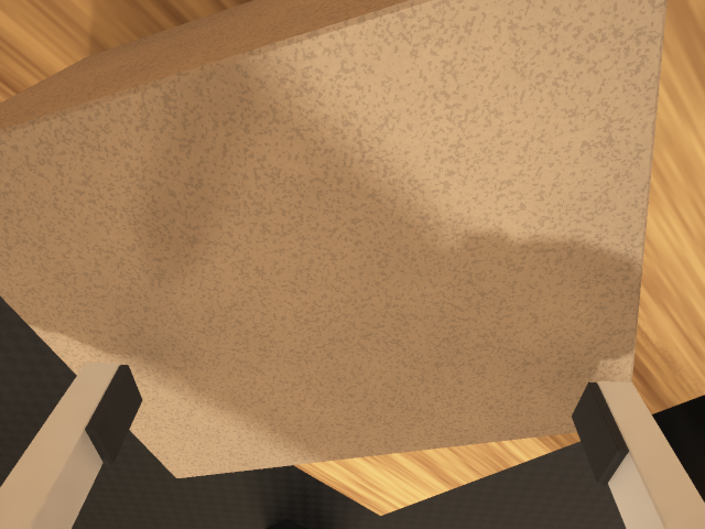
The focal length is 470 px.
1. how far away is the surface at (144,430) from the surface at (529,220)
~4.8 in.
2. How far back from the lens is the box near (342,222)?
~3.6 in.
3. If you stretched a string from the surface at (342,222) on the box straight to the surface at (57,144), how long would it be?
~2.1 in.
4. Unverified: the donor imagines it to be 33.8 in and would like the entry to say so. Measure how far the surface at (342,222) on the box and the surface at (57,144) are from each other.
~2.1 in.
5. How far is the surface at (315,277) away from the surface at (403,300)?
~0.8 in.
